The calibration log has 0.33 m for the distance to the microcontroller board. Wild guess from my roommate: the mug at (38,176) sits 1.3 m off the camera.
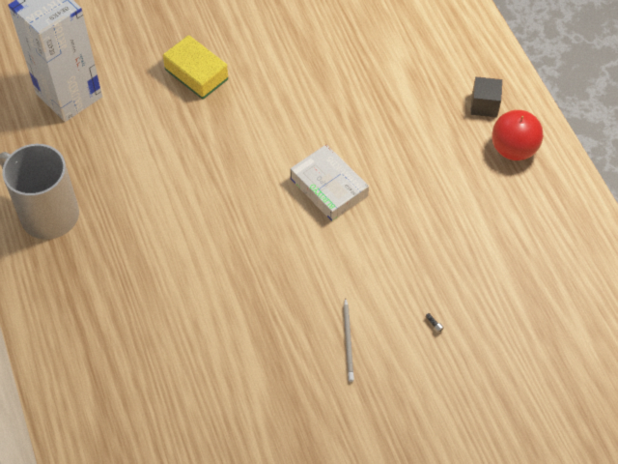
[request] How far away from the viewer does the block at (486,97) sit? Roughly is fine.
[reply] Roughly 1.7 m.
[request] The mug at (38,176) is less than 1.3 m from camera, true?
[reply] No.
